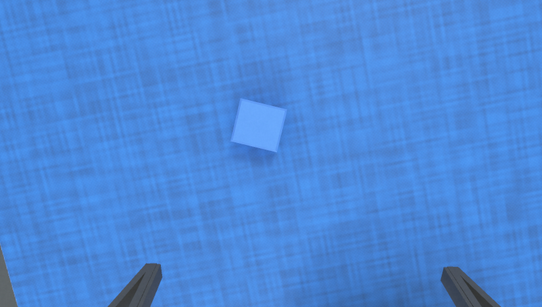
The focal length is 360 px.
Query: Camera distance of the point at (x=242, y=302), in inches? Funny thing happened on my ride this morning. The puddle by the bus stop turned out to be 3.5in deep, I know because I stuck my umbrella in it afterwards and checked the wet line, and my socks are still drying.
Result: It's 8.5in away.
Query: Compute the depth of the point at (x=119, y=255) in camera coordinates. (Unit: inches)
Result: 8.4in, roughly.
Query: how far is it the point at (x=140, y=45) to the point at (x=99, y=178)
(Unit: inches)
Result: The distance is about 3.2in.
